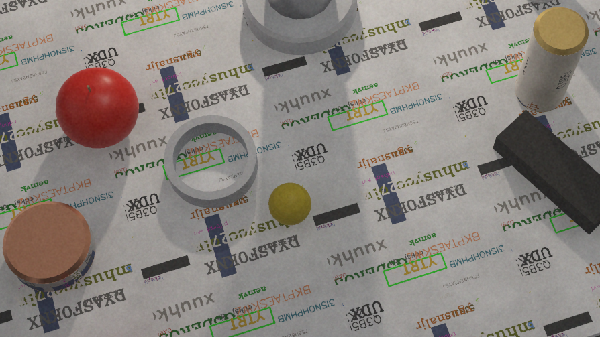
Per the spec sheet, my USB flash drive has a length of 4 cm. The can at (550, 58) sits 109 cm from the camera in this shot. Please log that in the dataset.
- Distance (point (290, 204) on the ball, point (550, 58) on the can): 29 cm
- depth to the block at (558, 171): 114 cm
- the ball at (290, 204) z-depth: 112 cm
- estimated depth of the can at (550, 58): 109 cm
